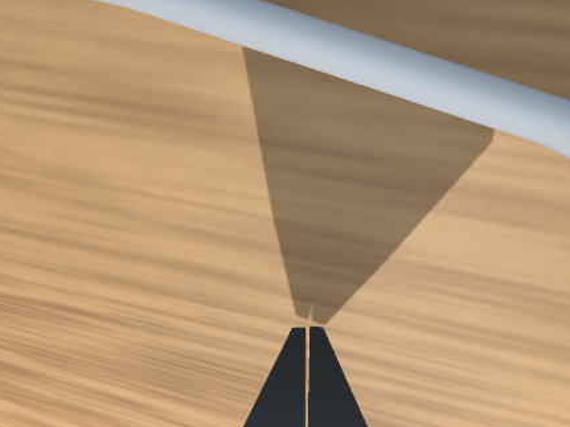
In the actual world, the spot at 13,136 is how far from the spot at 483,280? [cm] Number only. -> 10.7
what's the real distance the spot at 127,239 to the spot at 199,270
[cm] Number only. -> 2
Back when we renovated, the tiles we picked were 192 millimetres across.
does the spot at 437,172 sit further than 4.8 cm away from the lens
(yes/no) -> Yes.
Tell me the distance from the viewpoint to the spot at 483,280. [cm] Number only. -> 8.9
